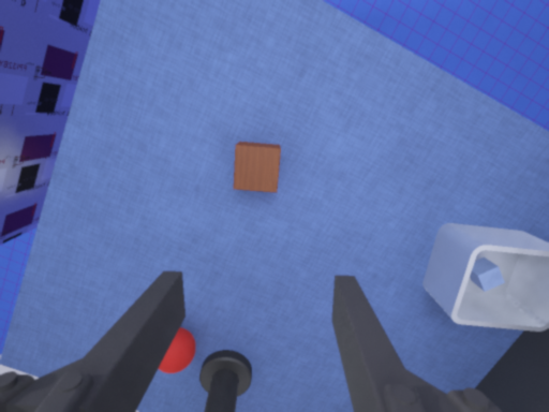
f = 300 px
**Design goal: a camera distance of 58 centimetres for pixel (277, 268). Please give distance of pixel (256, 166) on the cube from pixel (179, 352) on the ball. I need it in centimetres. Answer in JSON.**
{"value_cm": 30.5}

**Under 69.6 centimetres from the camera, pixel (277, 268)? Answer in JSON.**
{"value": true}

